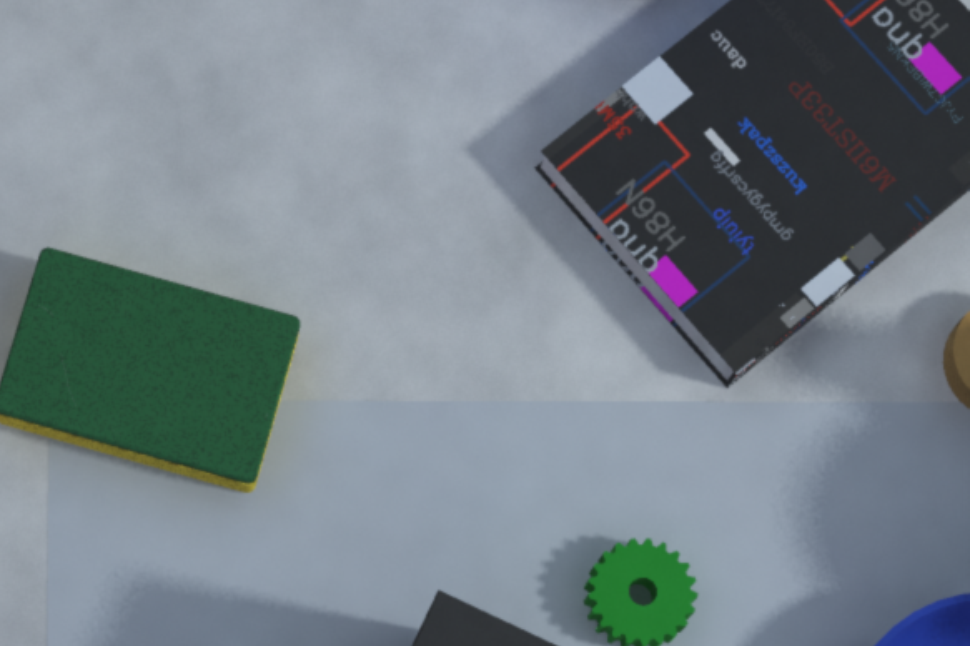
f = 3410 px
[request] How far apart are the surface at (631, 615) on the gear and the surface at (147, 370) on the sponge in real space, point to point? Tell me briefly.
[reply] The distance is about 0.22 m.
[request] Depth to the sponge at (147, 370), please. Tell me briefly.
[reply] Roughly 1.38 m from the viewpoint.
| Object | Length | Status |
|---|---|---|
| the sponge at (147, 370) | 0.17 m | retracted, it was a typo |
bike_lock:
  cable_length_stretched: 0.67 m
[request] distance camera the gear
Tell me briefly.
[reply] The gear sits about 1.36 m away.
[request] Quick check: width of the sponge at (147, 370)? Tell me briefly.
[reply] 0.07 m, roughly.
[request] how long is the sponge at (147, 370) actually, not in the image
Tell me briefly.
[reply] Somewhere around 0.11 m.
